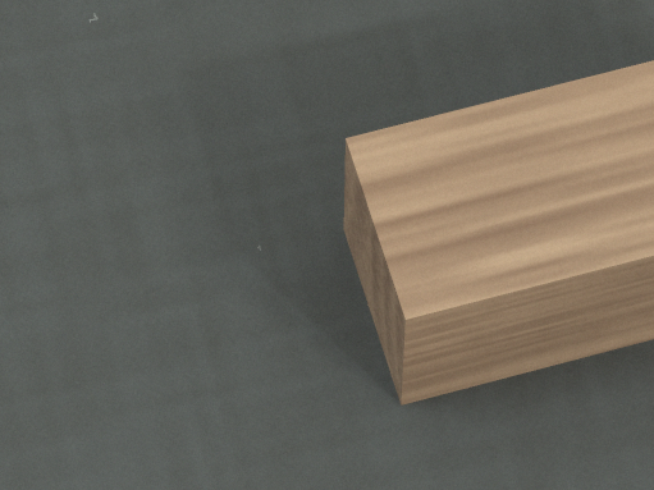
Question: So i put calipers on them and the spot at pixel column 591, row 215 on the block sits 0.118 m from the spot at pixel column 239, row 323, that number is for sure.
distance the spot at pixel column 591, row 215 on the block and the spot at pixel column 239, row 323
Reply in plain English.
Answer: 0.118 m

